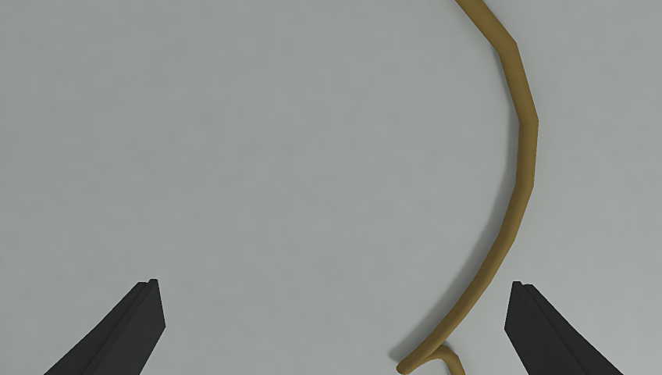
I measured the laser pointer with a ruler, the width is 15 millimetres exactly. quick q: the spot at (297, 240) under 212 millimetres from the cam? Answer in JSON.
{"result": true}
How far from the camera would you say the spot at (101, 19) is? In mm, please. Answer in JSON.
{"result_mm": 147}
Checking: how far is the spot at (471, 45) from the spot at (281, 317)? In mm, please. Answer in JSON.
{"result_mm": 137}
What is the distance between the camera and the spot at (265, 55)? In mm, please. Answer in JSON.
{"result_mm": 151}
